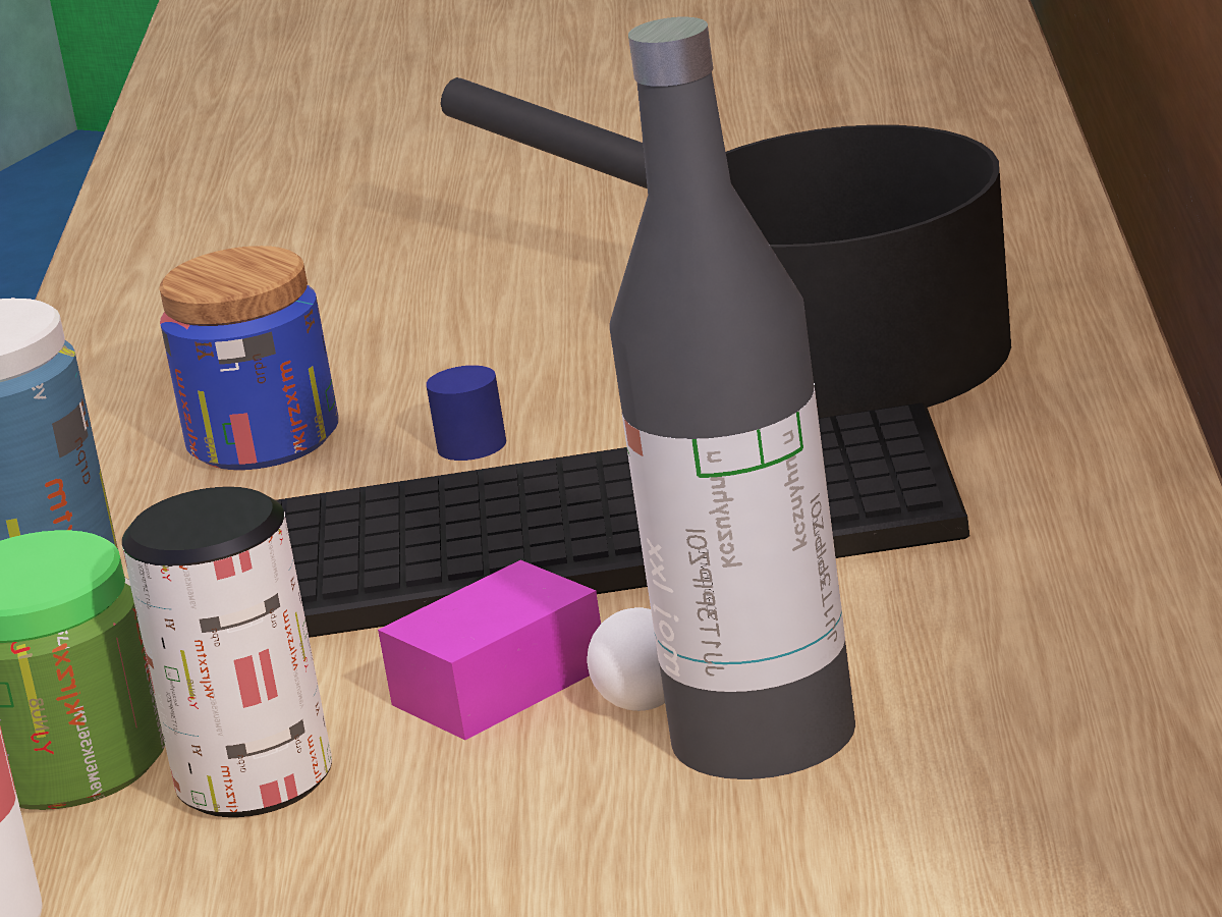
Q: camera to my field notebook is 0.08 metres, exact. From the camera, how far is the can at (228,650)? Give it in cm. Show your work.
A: True size ≈ 6.5 cm
Edges: (149, 668), (308, 636)
Size in the image = √((308 − 149)² + (668 − 636)²) = 162 px
Focal length ≈ 3420 px
Distance = focal length × true size ÷ size in the image = 3420 × 6.5 ÷ 162 = 137.2 cm
